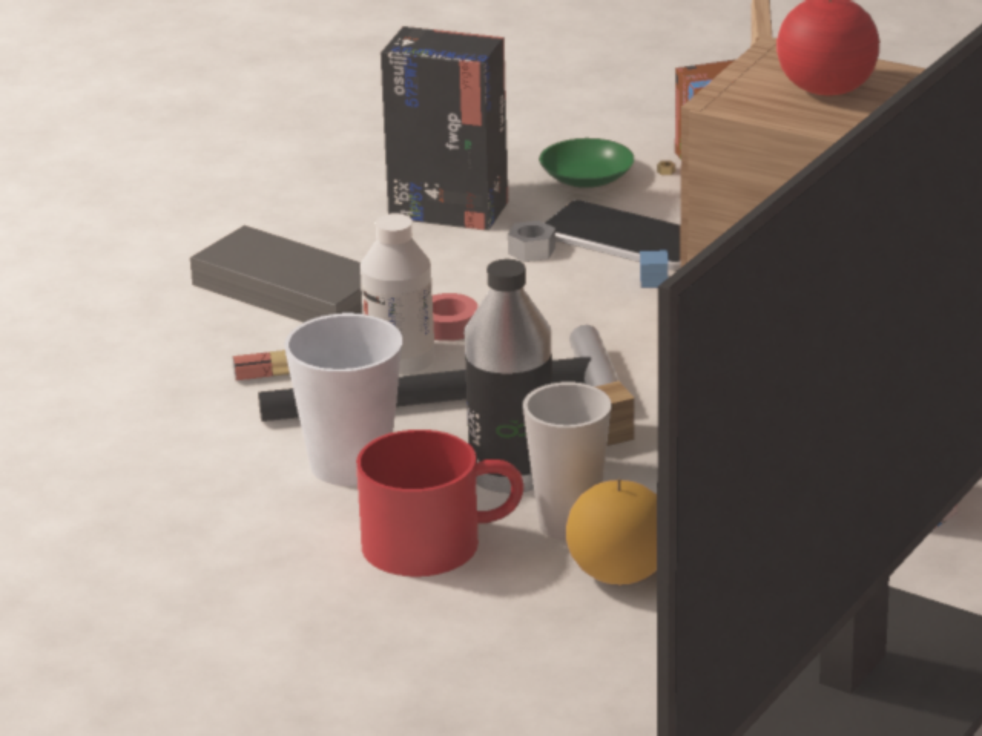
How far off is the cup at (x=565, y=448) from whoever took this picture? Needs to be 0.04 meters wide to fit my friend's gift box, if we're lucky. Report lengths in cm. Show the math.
True size ≈ 5.4 cm
Edges: (531, 461), (603, 461)
Apparent size = 603 - 531 = 72 px
Focal length ≈ 3000 px
Depth = focal length * true size / apparent size = 3000 * 5.4 / 72 = 225.0 cm
